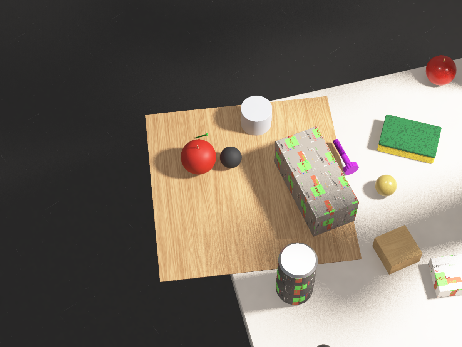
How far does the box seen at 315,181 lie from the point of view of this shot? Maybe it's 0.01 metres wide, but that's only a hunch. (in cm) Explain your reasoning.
True size: about 10.4 cm
Edges: (291, 193), (339, 168)
Apparent size = sqrt((339 - 291)^2 + (193 - 168)^2) = 54 px
Focal length: about 920 px
Depth = focal length * true size / apparent size = 920 * 10.4 / 54 = 177.2 cm
